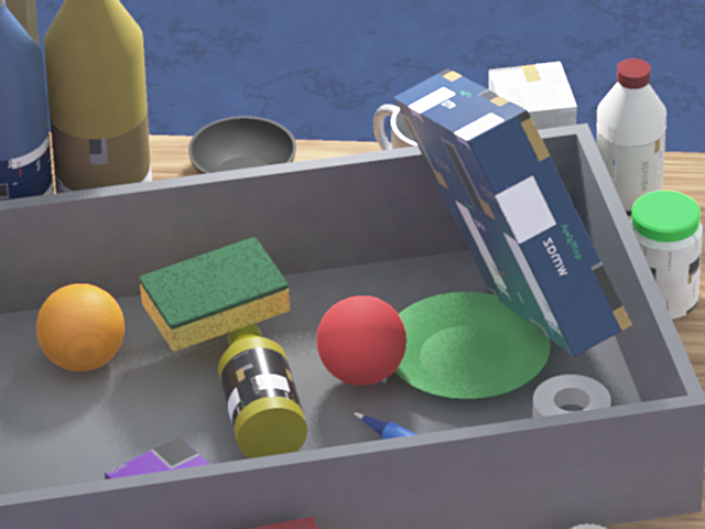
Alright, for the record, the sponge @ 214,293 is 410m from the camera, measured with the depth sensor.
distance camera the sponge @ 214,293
Roughly 3.15m. The 410m figure must have the wrong number or unit.
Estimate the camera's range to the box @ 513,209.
2.95m
